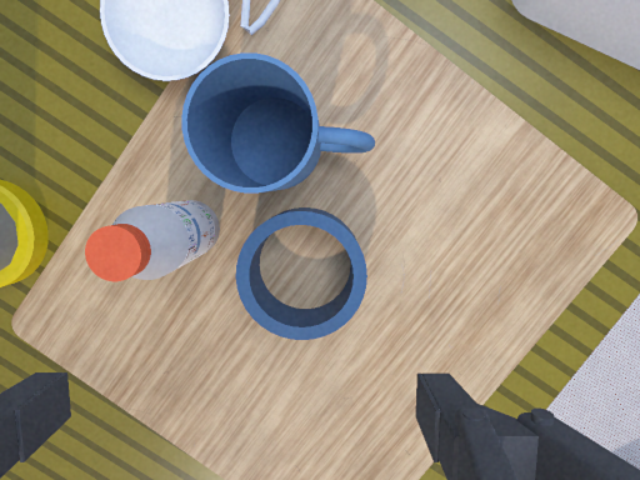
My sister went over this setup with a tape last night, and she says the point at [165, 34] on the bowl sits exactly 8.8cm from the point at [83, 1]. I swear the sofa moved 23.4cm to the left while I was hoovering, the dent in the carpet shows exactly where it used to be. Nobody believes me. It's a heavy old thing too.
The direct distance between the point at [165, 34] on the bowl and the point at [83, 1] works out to 8.8cm.
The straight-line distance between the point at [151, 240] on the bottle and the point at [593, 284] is 42.6cm.
